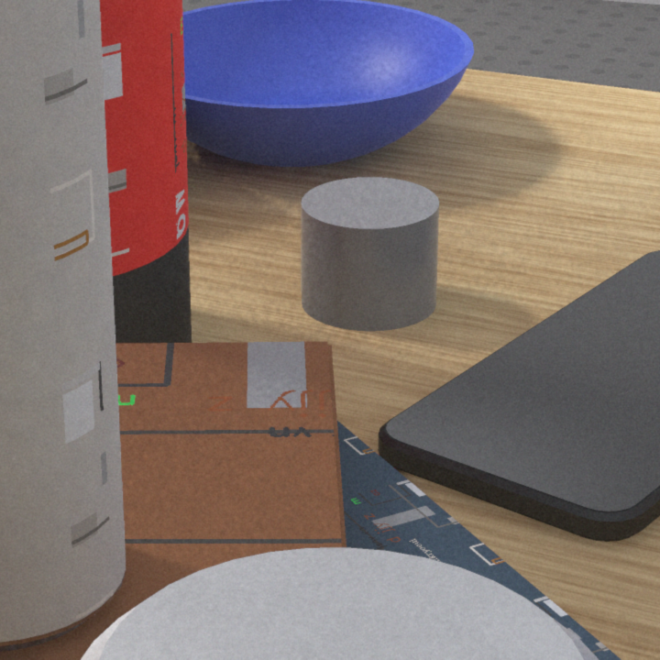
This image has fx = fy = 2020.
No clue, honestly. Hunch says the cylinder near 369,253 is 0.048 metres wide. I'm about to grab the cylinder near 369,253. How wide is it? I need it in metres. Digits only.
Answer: 0.04
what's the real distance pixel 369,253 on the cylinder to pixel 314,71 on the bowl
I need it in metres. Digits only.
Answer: 0.208
